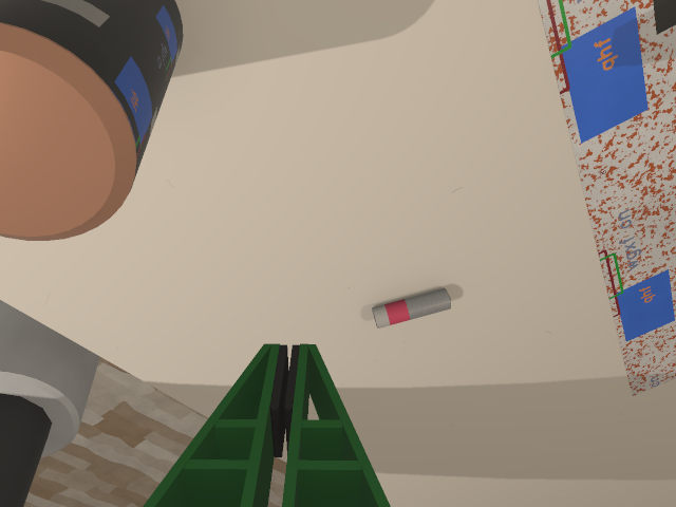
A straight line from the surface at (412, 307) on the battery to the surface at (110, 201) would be 235 mm long.
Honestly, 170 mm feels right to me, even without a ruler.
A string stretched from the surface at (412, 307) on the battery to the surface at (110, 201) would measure 235 mm.
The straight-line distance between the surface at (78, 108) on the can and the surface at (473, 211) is 241 mm.
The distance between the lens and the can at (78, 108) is 111 mm.
